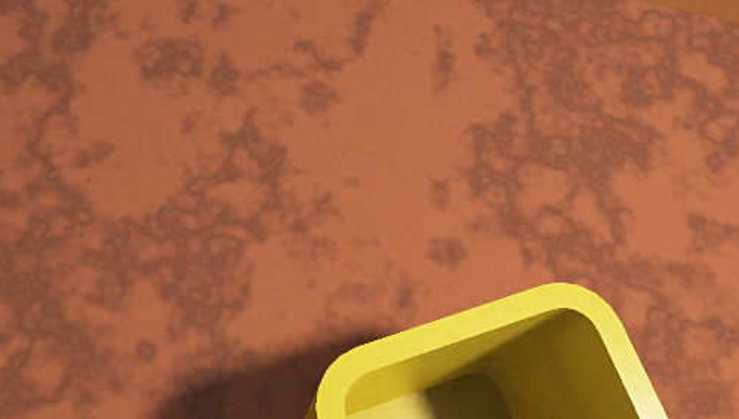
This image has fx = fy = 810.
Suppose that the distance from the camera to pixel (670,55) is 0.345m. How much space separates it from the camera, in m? 0.345m
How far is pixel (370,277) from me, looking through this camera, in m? 0.289m
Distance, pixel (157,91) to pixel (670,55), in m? 0.21m
